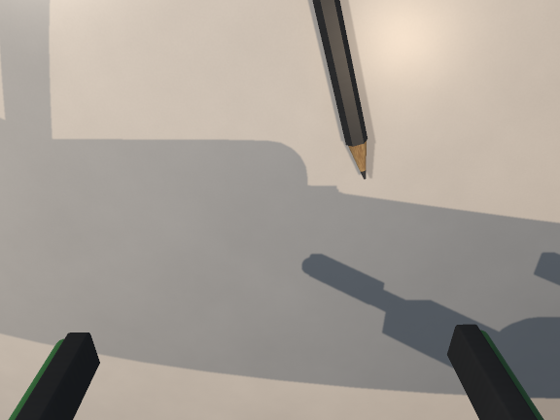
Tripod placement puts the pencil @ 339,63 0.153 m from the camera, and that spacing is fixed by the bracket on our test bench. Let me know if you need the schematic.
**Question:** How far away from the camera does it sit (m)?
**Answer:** It's 0.153 m away.

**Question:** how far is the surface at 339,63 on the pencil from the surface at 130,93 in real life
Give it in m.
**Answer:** It comes to 0.093 m.

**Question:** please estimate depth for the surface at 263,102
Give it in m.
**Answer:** That's 0.171 m.

